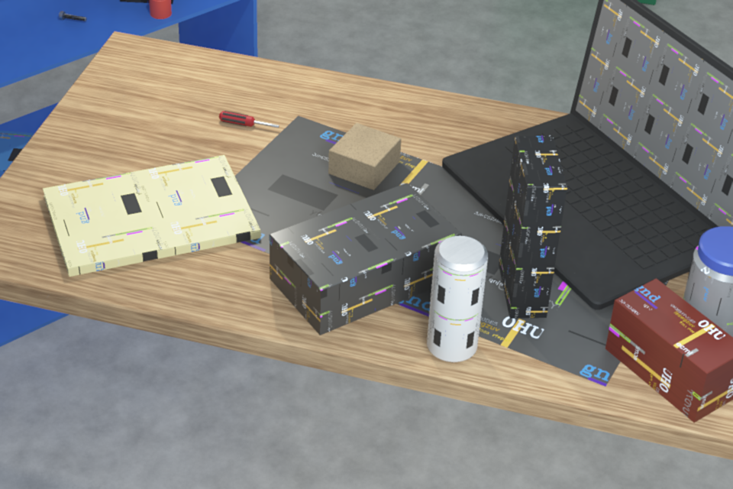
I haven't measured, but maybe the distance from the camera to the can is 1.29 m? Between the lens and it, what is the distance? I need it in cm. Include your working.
Real size ≈ 5.1 cm
Edge pixels: (430, 296), (481, 301)
Size in pixels = √((481 - 430)² + (301 - 296)²) = 51 px
Focal length ≈ 1450 px
Distance from the camera = focal length × real size / size in pixels = 1450 × 5.1 / 51 = 145.0 cm
